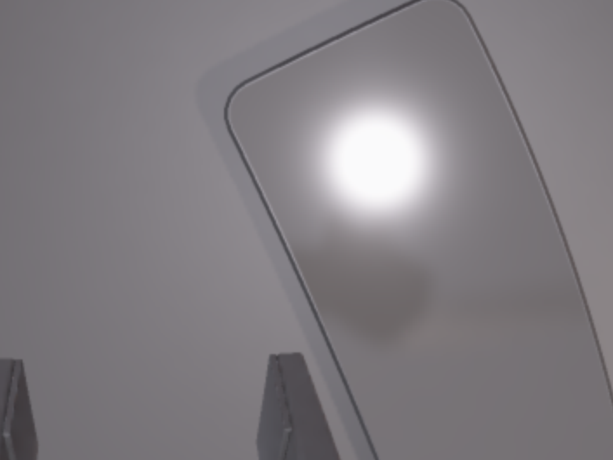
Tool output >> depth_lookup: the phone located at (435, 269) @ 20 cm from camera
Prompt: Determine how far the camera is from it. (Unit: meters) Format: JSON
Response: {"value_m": 0.2}

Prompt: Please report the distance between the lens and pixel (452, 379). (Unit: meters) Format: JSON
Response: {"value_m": 0.204}

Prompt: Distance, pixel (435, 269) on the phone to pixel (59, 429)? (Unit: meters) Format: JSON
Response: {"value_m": 0.138}

